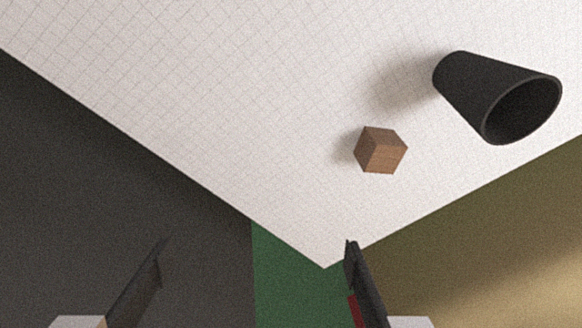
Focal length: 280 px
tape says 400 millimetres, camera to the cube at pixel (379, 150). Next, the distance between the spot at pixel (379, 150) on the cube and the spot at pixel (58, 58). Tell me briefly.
414 millimetres
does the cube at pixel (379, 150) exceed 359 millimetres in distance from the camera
Yes
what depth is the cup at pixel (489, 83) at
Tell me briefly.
Depth: 299 millimetres.
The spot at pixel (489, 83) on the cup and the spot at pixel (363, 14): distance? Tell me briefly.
Straight line: 162 millimetres.
